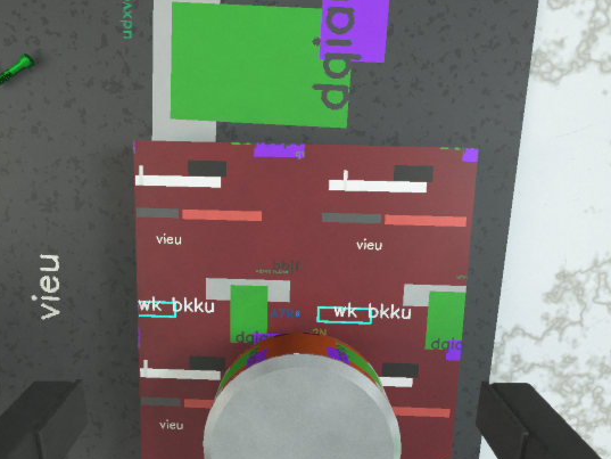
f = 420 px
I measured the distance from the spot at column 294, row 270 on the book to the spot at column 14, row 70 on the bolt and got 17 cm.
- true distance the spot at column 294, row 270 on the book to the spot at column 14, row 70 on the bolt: 17 cm.
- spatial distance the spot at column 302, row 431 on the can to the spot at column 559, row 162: 18 cm.
